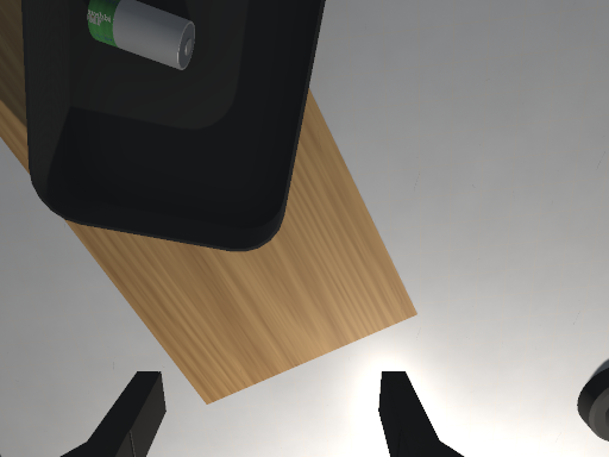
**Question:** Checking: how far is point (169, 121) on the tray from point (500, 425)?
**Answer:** about 455 millimeters

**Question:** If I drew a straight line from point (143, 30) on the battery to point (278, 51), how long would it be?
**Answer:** about 94 millimeters

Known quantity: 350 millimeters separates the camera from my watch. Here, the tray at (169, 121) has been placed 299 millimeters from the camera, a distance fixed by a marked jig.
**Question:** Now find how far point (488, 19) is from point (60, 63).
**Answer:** about 317 millimeters

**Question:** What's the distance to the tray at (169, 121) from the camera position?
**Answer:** 299 millimeters

